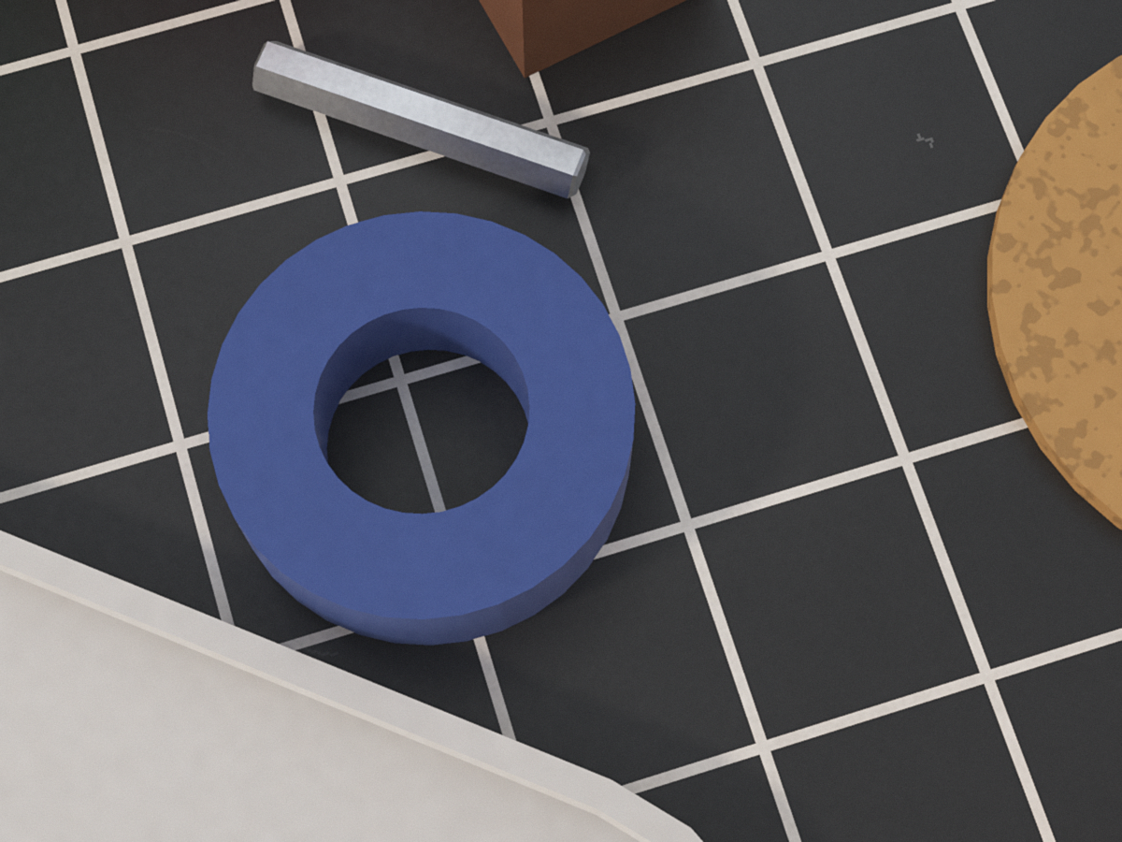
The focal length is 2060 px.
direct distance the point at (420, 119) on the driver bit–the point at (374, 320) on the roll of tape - 1.6in.
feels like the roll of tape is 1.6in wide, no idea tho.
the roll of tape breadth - 2.5in.
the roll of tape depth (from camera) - 12.2in.
